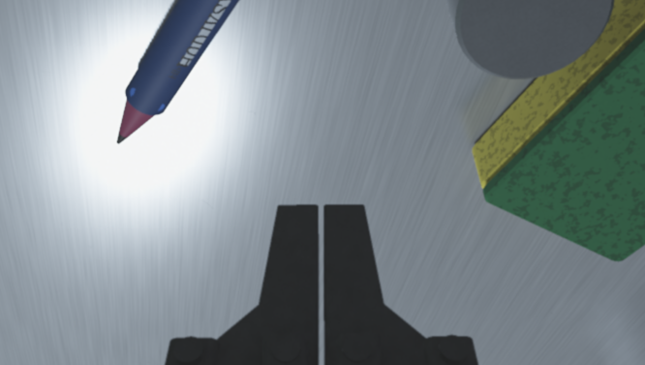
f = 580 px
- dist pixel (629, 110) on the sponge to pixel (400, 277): 14.1 centimeters.
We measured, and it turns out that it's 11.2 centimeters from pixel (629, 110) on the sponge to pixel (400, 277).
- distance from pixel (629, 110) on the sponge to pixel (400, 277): 11.2 centimeters.
